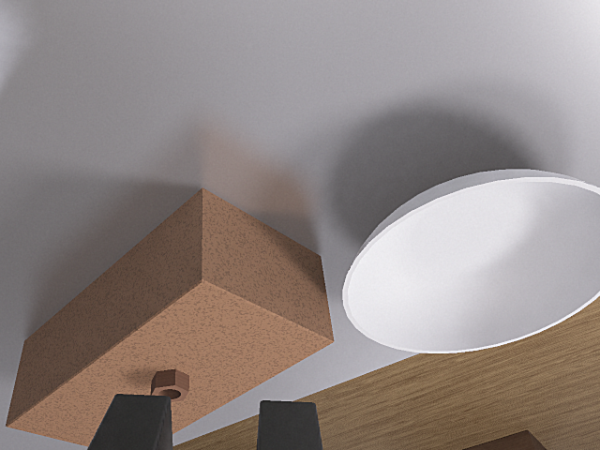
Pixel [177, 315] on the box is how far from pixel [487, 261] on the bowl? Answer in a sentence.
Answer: Taking depth into account, pixel [487, 261] on the bowl and pixel [177, 315] on the box are 20.3 centimeters apart.
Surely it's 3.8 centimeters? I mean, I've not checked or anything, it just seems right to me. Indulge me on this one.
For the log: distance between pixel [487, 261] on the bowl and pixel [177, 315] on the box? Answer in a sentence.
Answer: A string stretched from pixel [487, 261] on the bowl to pixel [177, 315] on the box would measure 20.3 centimeters.
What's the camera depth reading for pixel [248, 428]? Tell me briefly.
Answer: The z-distance from the camera to pixel [248, 428] is 240.2 centimeters.
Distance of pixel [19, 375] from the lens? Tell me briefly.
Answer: The distance between the lens and pixel [19, 375] is 40 centimeters.
